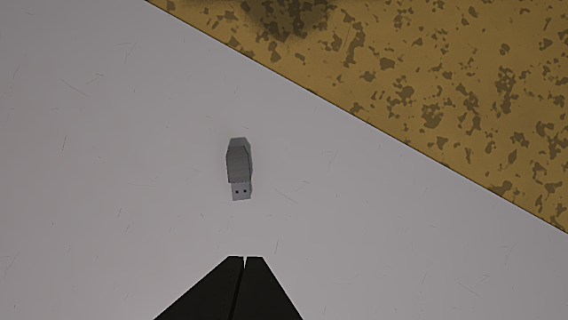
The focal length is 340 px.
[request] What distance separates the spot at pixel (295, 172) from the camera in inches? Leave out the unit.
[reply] 9
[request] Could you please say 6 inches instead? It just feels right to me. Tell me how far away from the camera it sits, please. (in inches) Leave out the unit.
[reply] 9
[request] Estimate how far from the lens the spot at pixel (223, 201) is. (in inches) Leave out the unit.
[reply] 9
